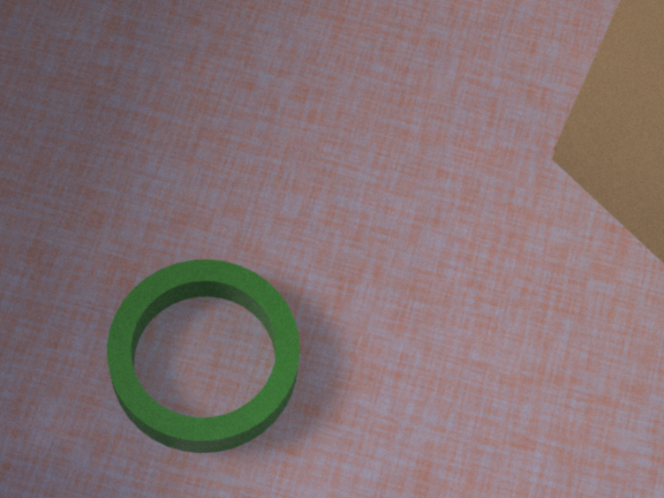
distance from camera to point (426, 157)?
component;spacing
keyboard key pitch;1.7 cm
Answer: About 83.1 cm from the camera.
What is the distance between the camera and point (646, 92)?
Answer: About 71.5 cm.
